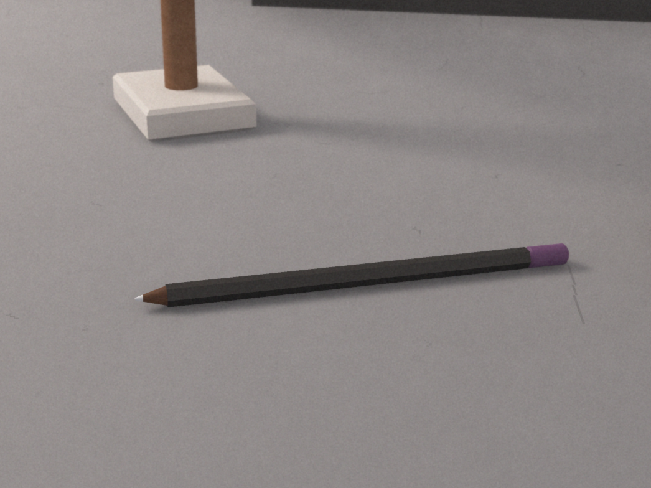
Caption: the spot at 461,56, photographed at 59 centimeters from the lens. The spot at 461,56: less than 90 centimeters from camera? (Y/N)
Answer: Y.
